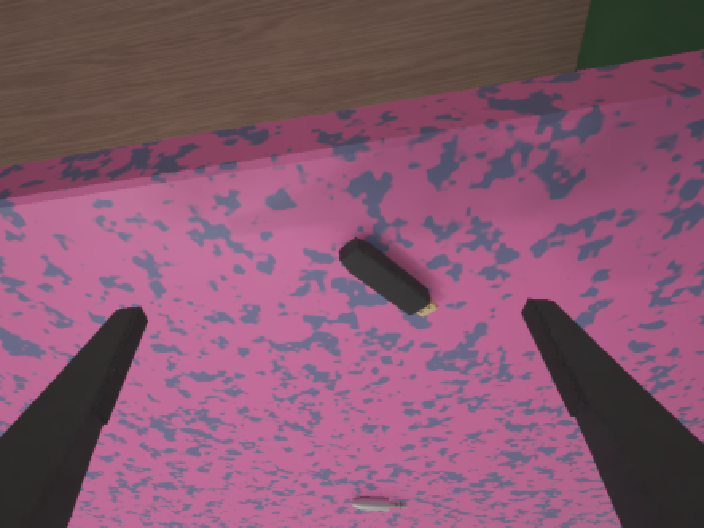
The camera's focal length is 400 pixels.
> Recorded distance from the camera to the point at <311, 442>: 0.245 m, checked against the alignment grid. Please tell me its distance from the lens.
0.245 m.
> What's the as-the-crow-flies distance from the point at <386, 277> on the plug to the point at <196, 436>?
0.169 m.
